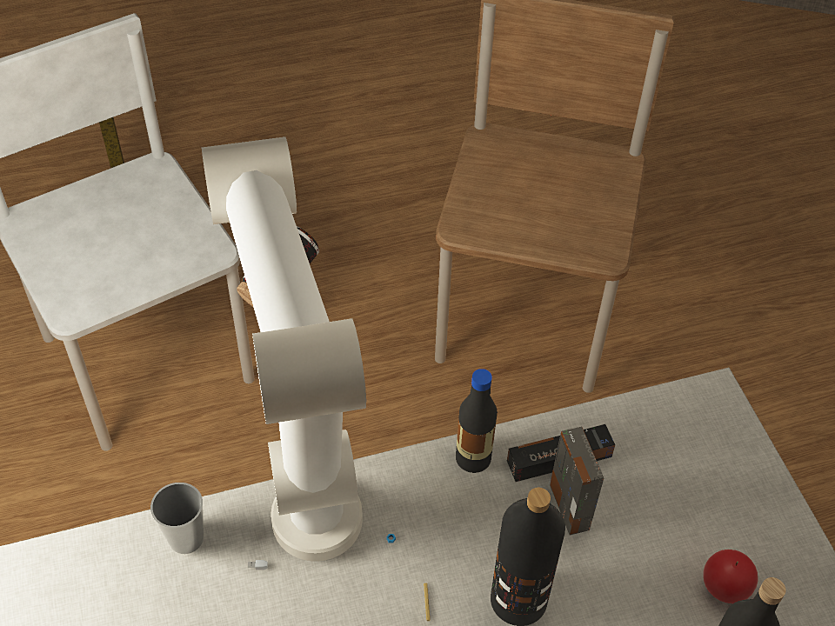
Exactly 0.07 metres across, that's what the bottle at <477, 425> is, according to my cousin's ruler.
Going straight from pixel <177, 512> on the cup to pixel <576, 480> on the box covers 0.76 metres.
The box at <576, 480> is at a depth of 2.17 metres.
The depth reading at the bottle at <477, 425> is 2.24 metres.
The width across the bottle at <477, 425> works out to 0.07 metres.
